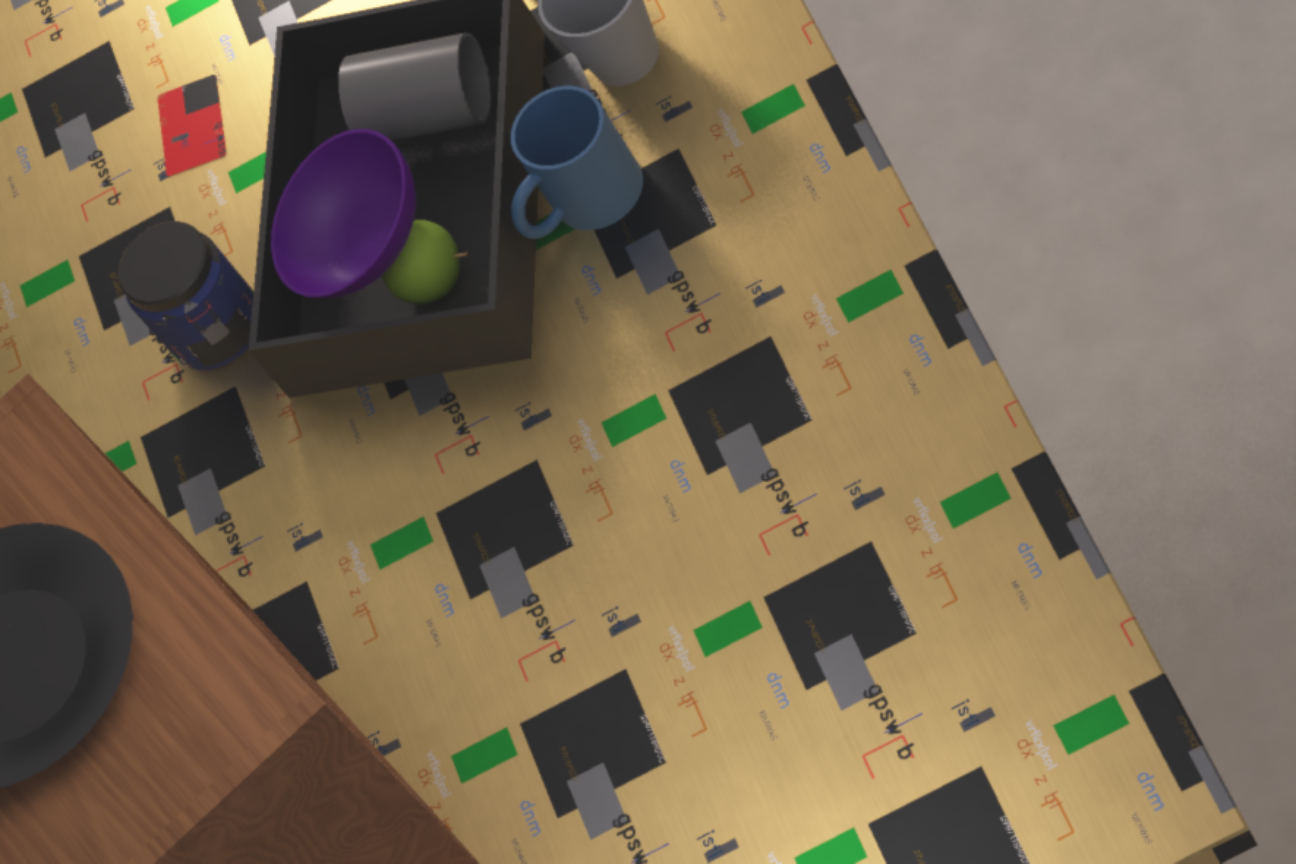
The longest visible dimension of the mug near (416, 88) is 0.12 metres.
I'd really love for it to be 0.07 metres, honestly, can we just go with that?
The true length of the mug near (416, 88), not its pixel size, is 0.12 metres.
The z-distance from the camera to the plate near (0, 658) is 2.46 metres.
